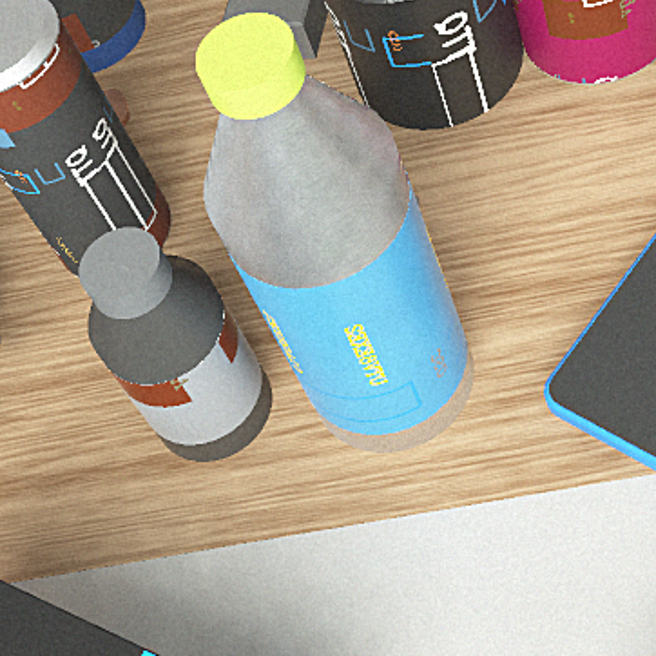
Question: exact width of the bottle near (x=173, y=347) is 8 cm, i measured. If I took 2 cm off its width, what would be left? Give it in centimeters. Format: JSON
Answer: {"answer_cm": 6}

